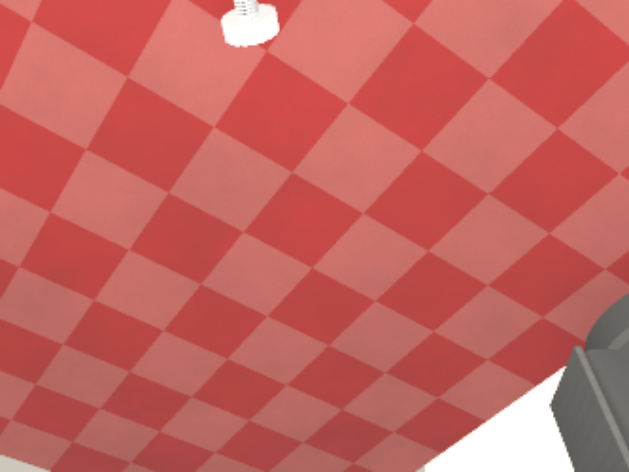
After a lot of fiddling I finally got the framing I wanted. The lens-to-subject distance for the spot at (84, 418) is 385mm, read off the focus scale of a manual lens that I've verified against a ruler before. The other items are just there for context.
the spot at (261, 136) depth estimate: 279mm
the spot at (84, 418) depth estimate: 385mm
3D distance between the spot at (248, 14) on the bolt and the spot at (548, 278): 190mm
